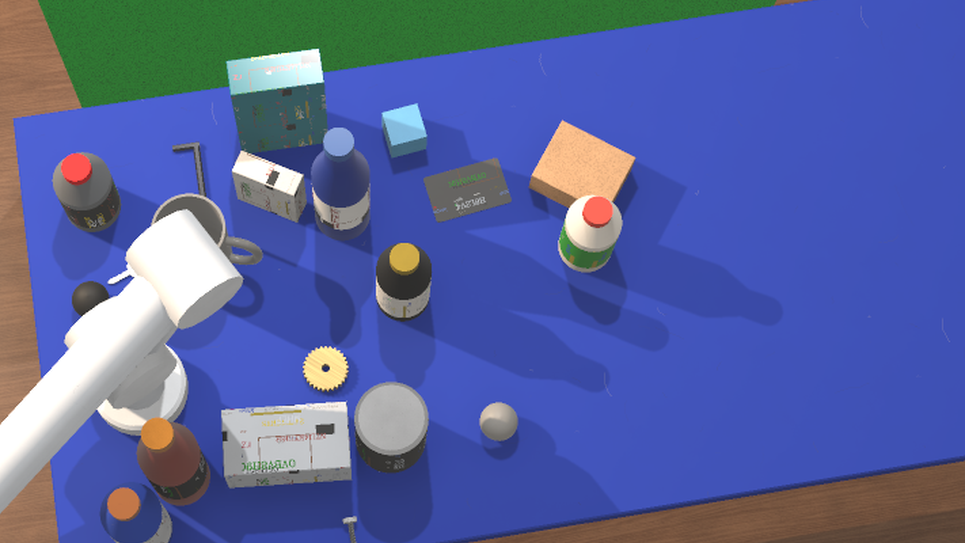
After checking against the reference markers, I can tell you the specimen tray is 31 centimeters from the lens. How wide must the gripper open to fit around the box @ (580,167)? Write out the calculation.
Depth: about 202.6 cm
Endpoints: (544, 153), (618, 190)
Size in the image = sqrt((618 - 544)^2 + (190 - 153)^2) = 83 px
Focal length: about 1880 px
Actual size = depth * size in the image / focal length = 202.6 * 83 / 1880 = 8.9 cm
